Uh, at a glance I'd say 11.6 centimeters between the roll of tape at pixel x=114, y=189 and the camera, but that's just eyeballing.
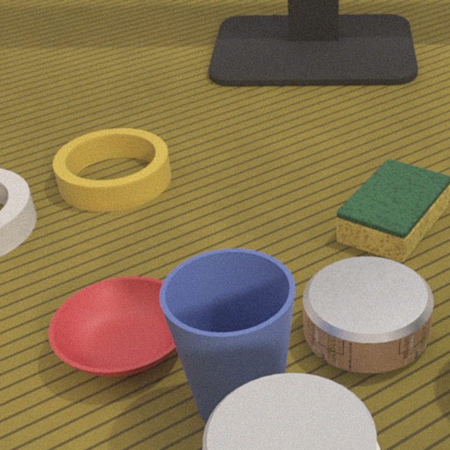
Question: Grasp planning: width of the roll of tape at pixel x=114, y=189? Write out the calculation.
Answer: Distance from the camera: about 66.1 cm
Edges: (56, 178), (168, 161)
Apparent span = sqrt((168 - 56)^2 + (178 - 161)^2) = 113 px
Focal length: about 800 px
Physical span = distance from the camera * apparent span / focal length = 66.1 * 113 / 800 = 9.3 cm
